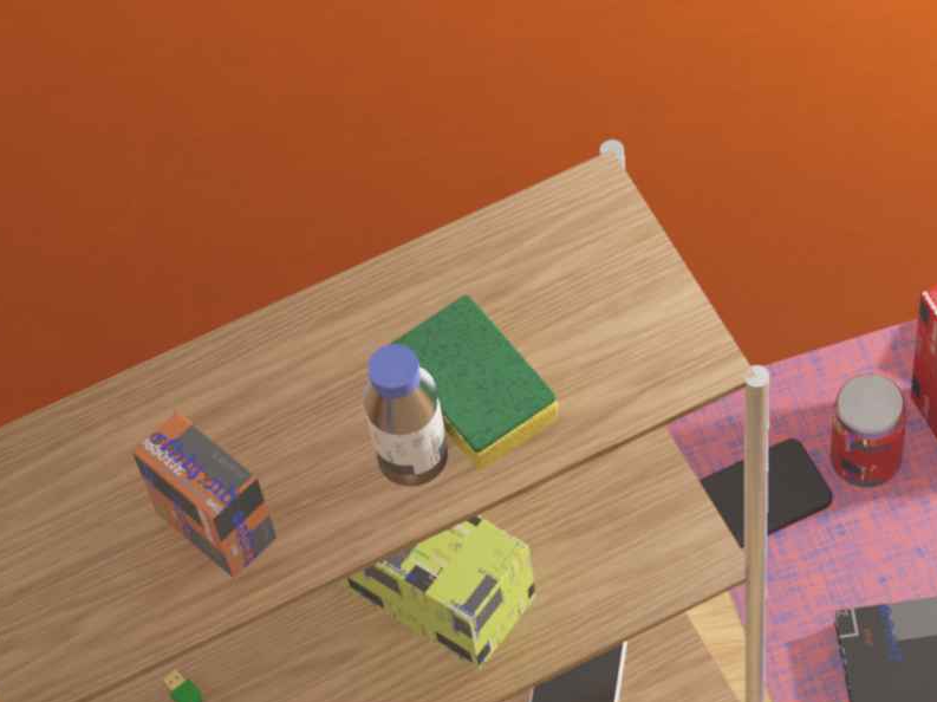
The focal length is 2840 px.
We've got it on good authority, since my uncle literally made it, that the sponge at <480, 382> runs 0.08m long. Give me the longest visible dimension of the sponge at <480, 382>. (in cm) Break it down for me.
Actual span = 8.0 cm (from the question)
There's nothing to calculate: the length is 8.0 cm.
